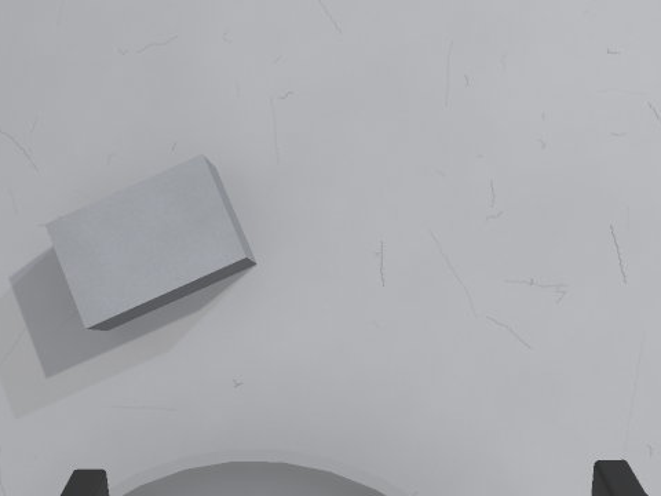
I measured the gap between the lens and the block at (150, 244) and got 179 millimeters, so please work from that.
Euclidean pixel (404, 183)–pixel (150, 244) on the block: 59 millimeters
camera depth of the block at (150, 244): 179 millimeters
